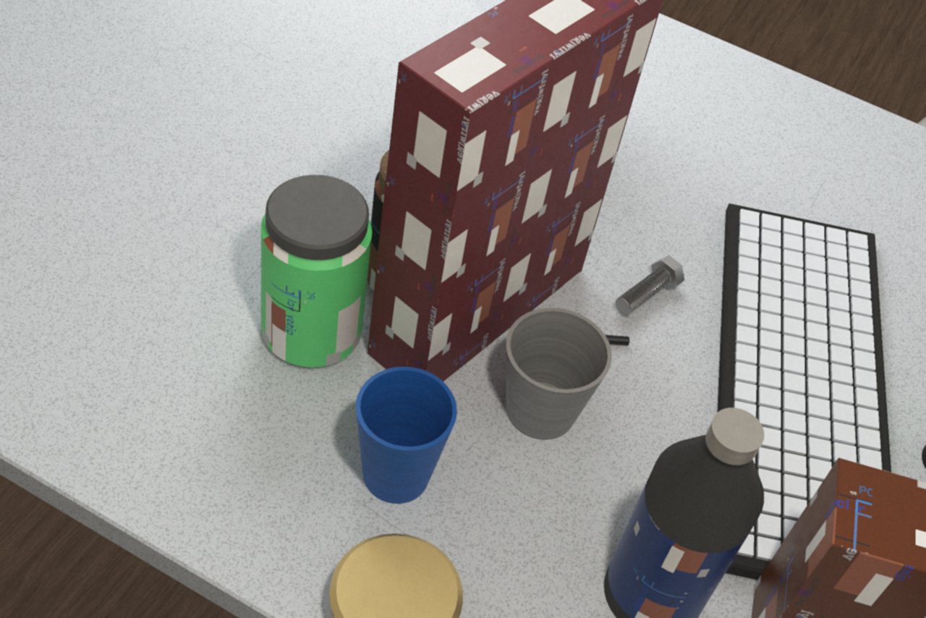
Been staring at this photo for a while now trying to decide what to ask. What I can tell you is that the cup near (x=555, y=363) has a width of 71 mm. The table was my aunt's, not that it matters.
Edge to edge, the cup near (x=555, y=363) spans 71 mm.
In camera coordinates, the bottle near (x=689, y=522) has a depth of 712 mm.
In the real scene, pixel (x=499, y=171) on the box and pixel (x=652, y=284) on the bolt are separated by 259 mm, point to point.
